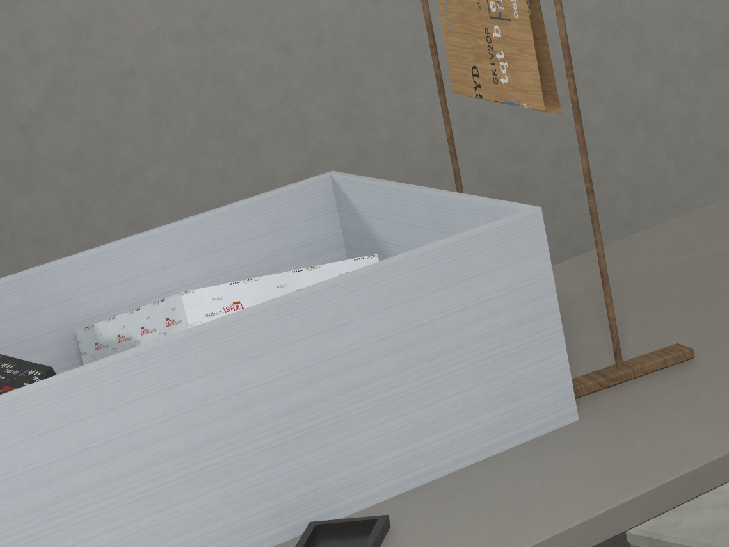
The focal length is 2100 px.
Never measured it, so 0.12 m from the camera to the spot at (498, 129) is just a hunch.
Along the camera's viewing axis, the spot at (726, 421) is 1.99 m out.
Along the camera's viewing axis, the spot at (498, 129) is 5.3 m out.
